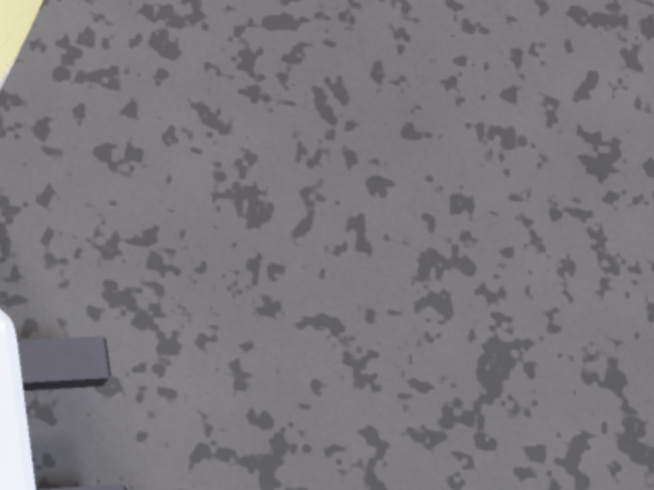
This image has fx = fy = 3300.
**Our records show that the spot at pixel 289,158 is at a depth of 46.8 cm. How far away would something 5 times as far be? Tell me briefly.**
It works out to 234 cm.

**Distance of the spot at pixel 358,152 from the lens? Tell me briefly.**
Depth: 47.1 cm.

